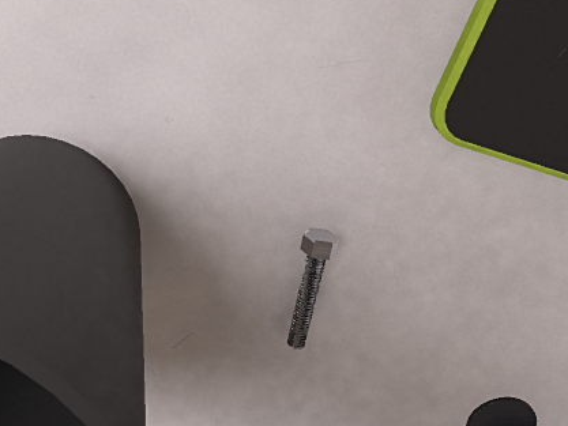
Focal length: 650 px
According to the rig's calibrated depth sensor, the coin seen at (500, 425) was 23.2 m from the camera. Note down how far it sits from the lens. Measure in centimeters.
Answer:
That 23.2 m doesn't fit this picture. I'd estimate 23.2 centimetres.
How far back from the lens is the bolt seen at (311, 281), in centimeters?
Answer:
The depth is 19.5 centimetres.
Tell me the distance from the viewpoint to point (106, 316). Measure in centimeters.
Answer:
11.4 centimetres, roughly.
